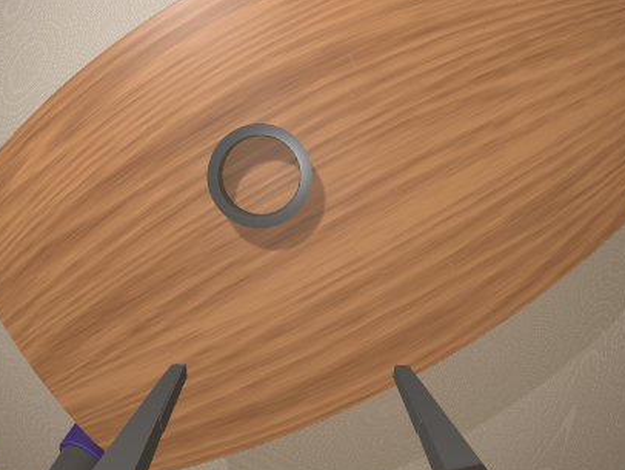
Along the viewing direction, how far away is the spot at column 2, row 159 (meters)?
0.3 m
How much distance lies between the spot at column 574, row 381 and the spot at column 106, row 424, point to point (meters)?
2.31 m
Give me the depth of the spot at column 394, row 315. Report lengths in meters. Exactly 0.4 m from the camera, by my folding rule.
0.4 m
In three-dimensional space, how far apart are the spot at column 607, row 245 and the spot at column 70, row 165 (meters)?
2.3 m
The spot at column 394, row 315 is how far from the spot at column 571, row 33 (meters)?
0.48 m
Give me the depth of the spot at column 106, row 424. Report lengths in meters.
0.41 m
